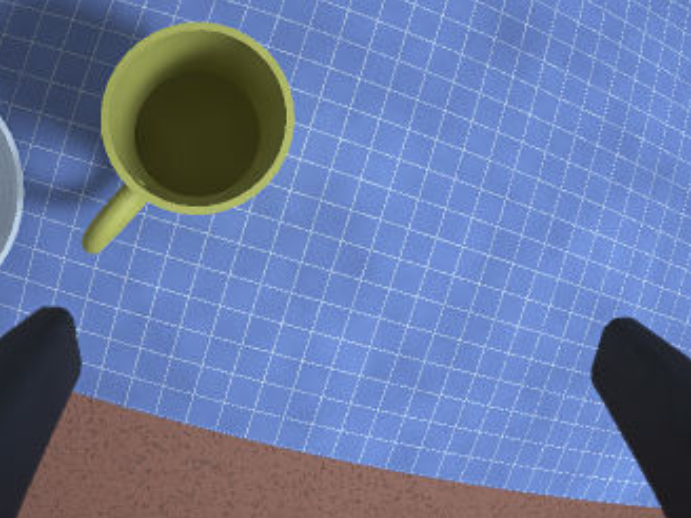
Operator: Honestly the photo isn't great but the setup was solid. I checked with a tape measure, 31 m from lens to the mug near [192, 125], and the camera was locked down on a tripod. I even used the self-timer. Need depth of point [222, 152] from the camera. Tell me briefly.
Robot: 31.9 cm.
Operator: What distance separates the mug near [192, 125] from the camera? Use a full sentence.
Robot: Roughly 31.3 cm. The 31 m figure must have the wrong number or unit.
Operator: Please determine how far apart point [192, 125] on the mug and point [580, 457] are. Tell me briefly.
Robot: Around 32.6 cm.
